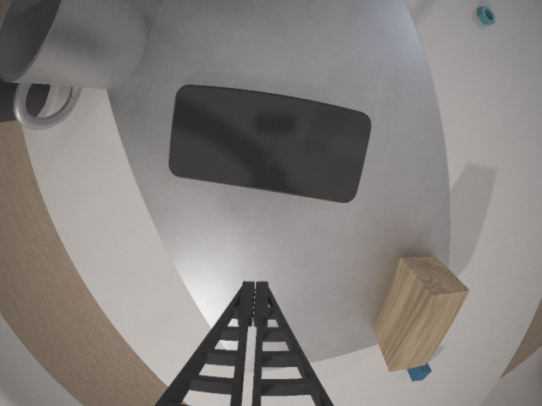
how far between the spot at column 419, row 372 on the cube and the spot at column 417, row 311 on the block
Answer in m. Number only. 0.199
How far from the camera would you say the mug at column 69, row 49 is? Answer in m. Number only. 0.087
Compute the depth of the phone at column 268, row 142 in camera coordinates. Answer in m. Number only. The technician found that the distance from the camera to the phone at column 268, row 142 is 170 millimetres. 0.17
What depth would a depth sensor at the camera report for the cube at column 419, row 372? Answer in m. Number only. 0.246
